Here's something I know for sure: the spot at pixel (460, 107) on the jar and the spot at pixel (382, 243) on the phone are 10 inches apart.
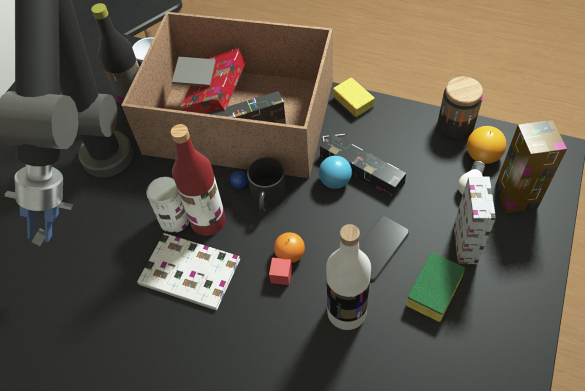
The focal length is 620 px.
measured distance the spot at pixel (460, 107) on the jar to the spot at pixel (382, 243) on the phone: 10 inches
